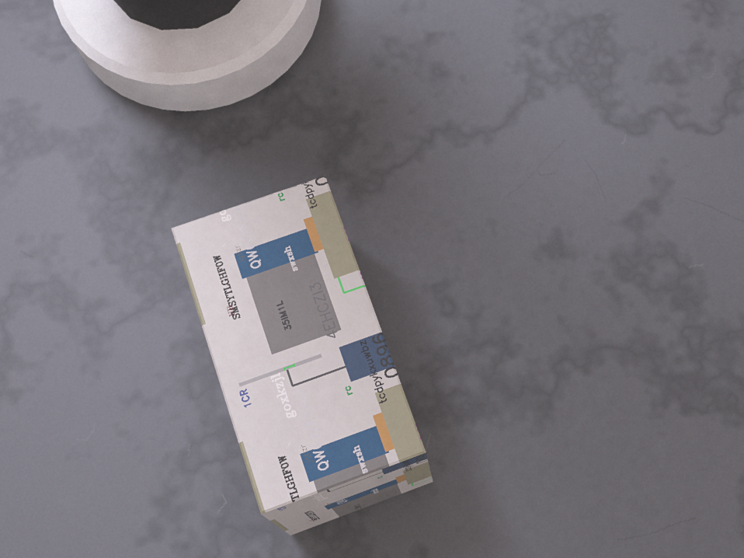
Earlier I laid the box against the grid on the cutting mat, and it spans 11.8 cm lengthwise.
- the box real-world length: 11.8 cm
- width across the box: 5.6 cm
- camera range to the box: 39.4 cm
